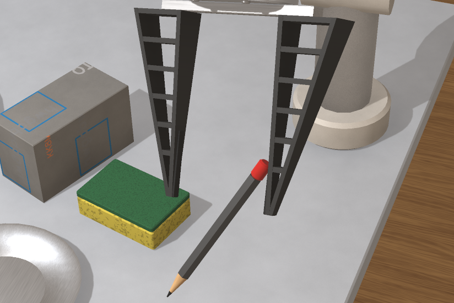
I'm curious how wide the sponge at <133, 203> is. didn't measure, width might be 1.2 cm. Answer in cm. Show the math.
Distance ≈ 99.3 cm
Endpoints: (118, 232), (148, 173)
Apparent span = √((148 - 118)² + (232 - 173)²) = 66 px
Focal length ≈ 1030 px
Real span = distance × apparent span / focal length = 99.3 × 66 / 1030 = 6.4 cm
